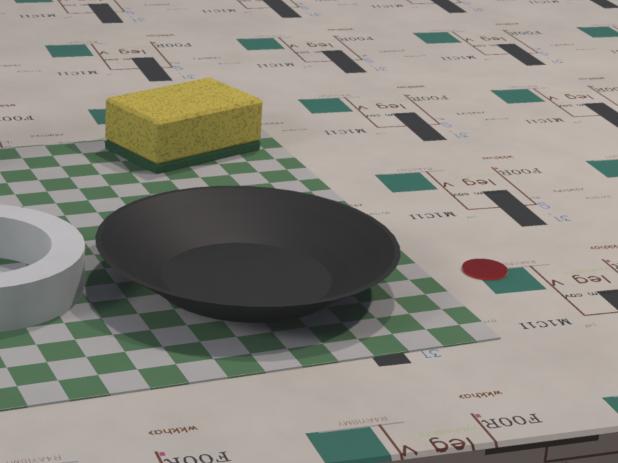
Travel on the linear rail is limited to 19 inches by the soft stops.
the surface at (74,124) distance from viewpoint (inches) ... 43.9
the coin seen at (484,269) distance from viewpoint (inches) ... 36.7
